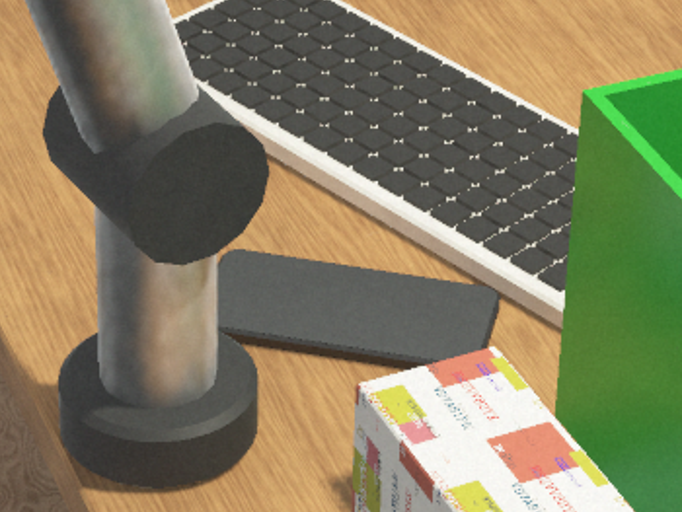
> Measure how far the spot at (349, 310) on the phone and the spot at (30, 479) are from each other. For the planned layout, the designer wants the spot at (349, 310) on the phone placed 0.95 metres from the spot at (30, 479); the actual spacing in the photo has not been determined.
About 1.01 metres apart.
